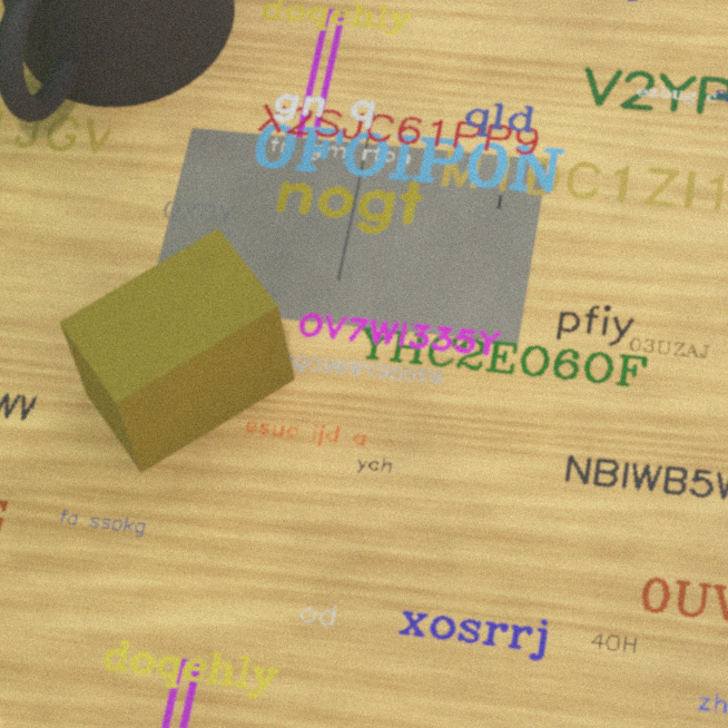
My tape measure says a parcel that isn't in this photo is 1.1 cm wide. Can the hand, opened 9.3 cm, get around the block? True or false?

true

